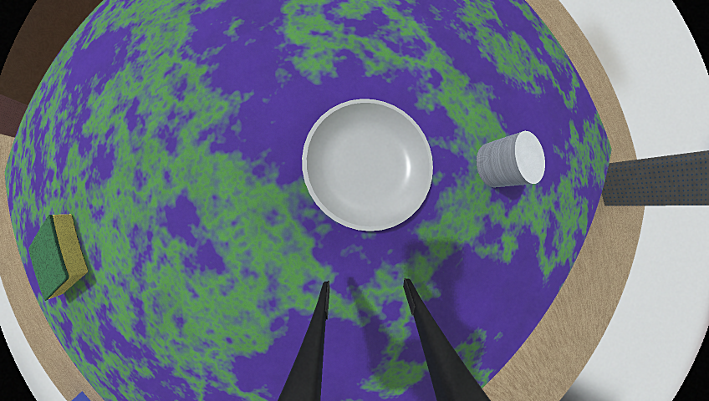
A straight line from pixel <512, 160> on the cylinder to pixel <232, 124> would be 212 mm long.
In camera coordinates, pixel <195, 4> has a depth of 143 mm.
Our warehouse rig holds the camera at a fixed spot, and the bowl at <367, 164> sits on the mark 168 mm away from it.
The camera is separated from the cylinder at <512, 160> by 146 mm.
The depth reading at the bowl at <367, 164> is 168 mm.
